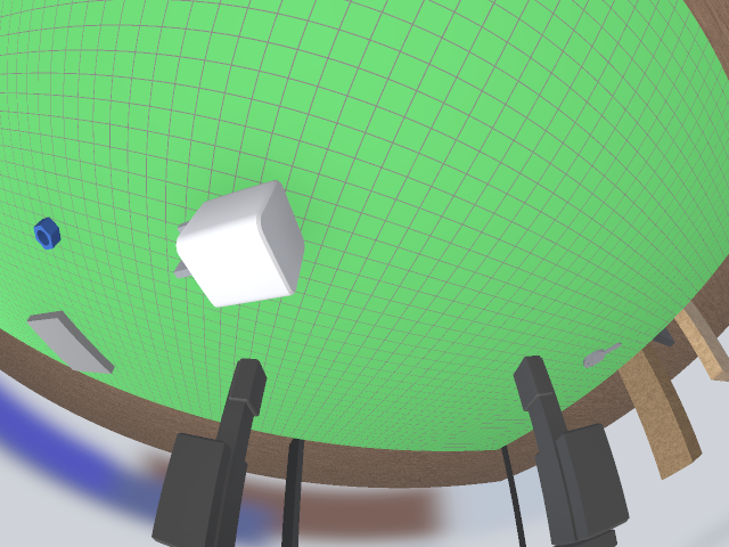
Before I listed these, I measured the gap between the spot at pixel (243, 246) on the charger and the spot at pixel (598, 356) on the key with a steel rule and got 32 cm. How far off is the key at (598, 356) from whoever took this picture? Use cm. 24.4 centimeters
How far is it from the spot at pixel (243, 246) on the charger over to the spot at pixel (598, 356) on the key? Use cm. 32 centimeters
